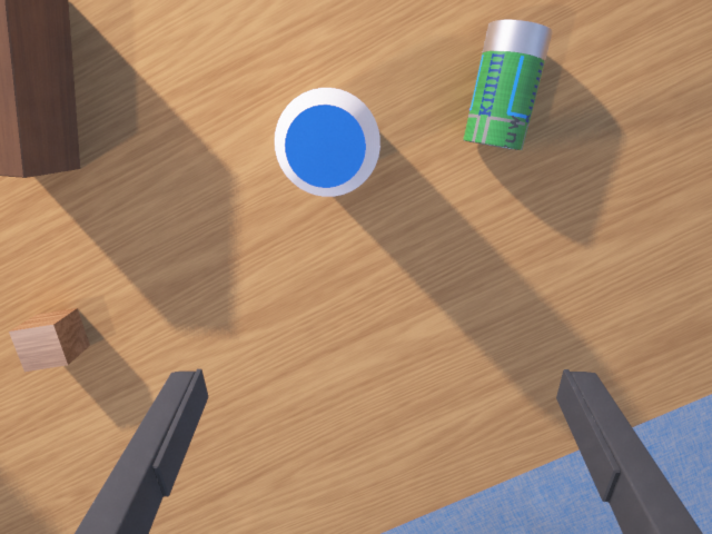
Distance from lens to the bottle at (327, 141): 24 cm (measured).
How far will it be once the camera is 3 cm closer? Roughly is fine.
21 cm
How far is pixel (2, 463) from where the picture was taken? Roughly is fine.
~46 cm
